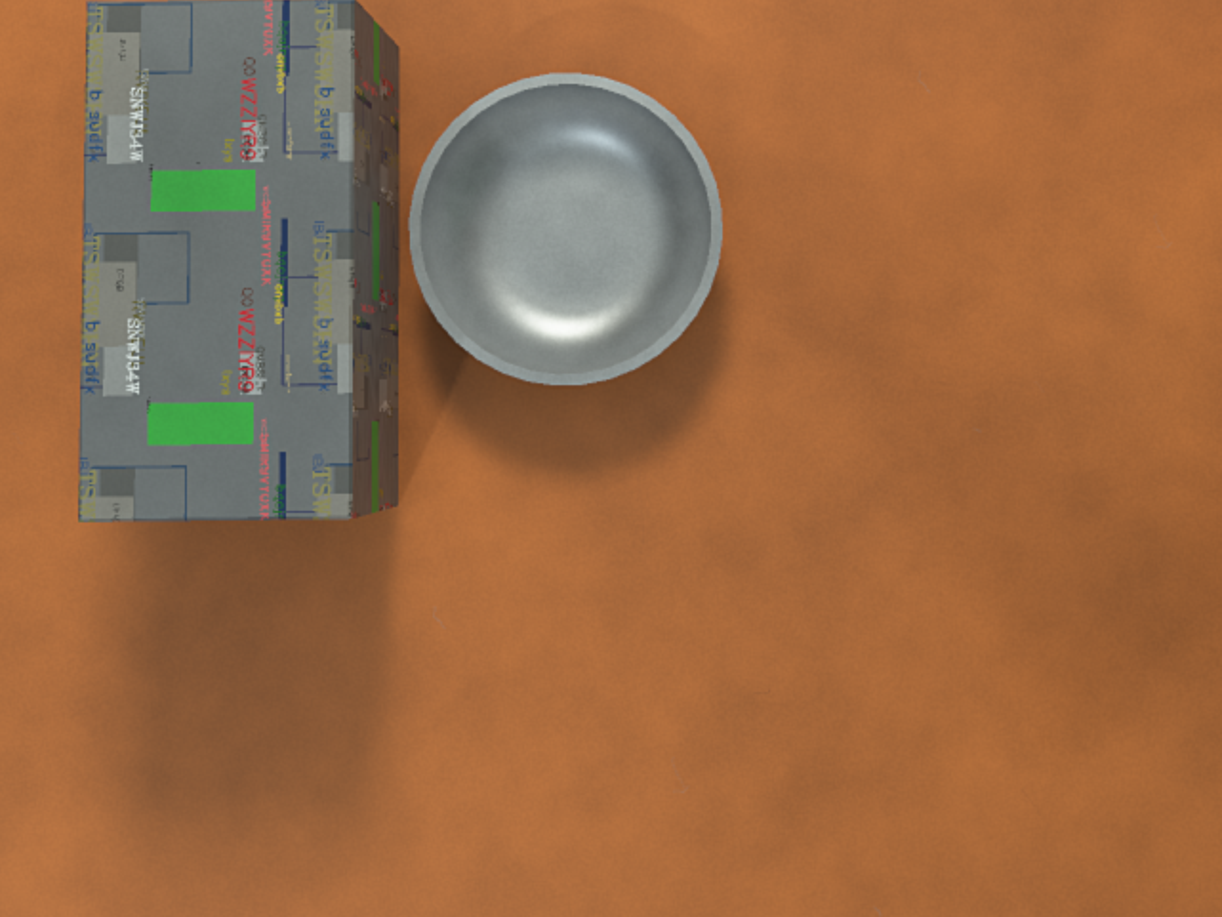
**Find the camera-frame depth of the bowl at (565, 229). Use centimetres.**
62

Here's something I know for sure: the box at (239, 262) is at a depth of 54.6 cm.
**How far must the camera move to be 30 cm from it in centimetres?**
24.6

